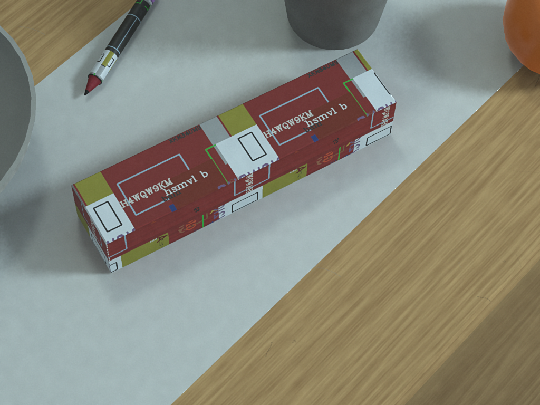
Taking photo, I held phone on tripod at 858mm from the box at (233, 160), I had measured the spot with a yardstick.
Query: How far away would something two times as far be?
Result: That comes to 1716mm.
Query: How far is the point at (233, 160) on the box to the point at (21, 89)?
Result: 143mm
